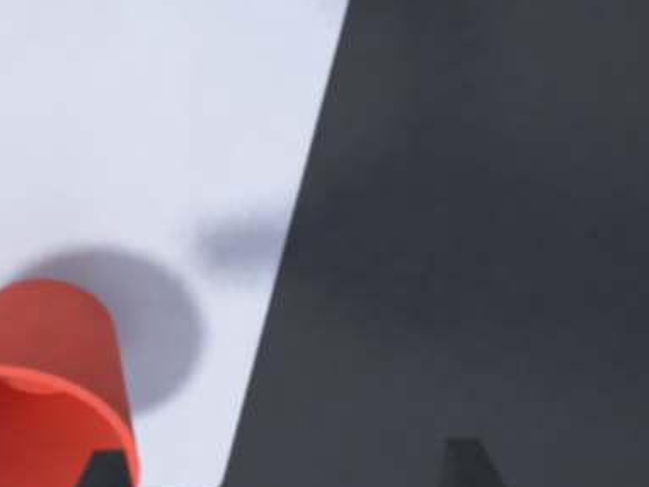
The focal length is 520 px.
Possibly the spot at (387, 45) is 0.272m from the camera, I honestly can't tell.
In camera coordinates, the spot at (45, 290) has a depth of 0.191m.
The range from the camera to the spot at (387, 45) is 0.214m.
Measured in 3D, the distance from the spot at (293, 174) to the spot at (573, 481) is 0.294m.
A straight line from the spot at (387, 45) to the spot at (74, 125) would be 0.125m long.
